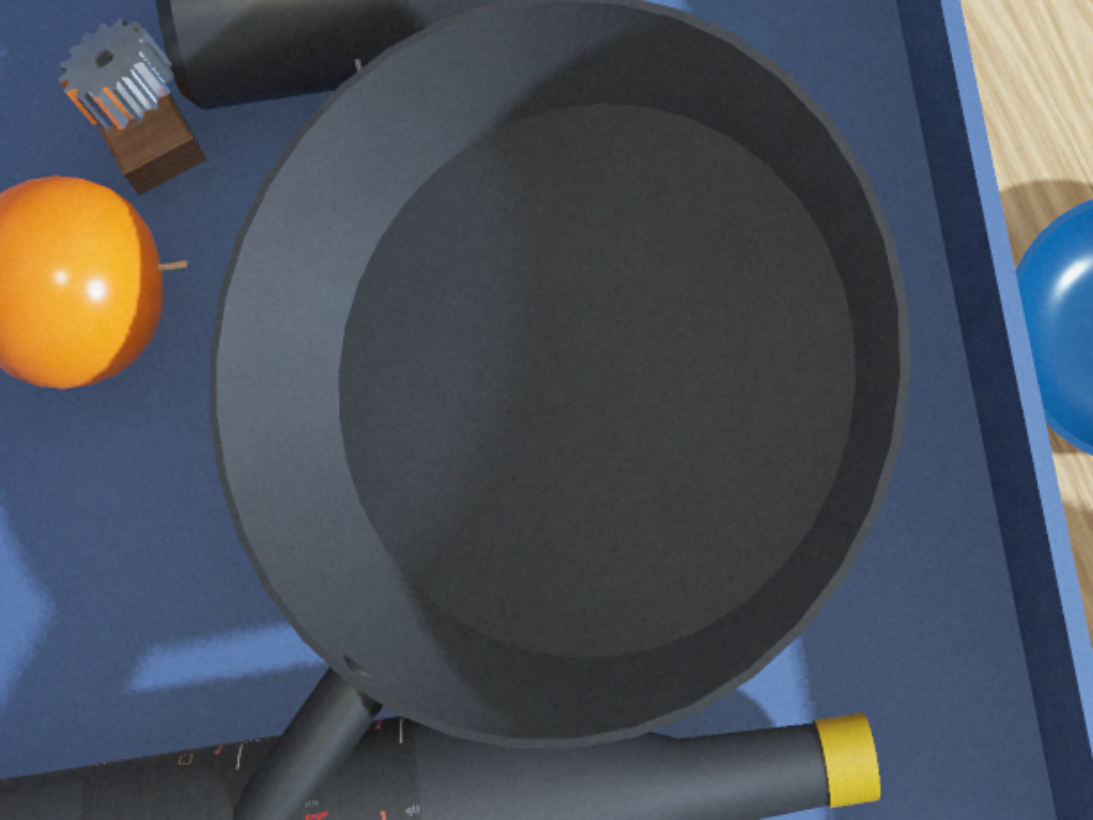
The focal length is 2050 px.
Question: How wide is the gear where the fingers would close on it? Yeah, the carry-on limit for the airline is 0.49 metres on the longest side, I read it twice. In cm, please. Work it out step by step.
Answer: Depth ≈ 71.4 cm
Opposite edges: (79, 106), (154, 42)
Apparent span = √((154 - 79)² + (106 - 42)²) = 99 px
Physical span = depth · apparent span / focal length = 71.4 · 99 / 2050 = 3.4 cm
